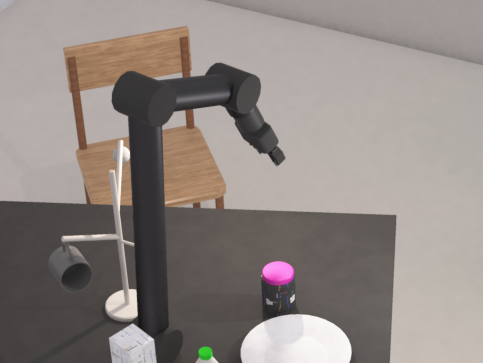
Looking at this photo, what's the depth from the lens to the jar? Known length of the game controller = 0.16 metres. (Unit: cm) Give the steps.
True size ~ 13.2 cm
Edge pixels: (277, 261), (279, 315)
Size in the image = sqrt((279 - 277)**2 + (315 - 261)**2) = 54 px
Focal length ~ 1400 px
Depth = focal length * true size / size in the image = 1400 * 13.2 / 54 = 342.2 cm
